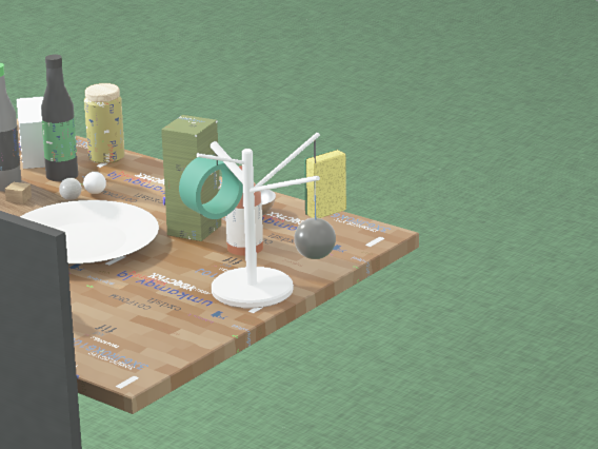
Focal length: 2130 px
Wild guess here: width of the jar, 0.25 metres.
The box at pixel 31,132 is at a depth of 3.94 metres.
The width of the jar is 0.07 metres.
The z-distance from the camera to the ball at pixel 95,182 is 3.82 metres.
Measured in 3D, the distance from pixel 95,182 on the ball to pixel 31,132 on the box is 0.2 metres.
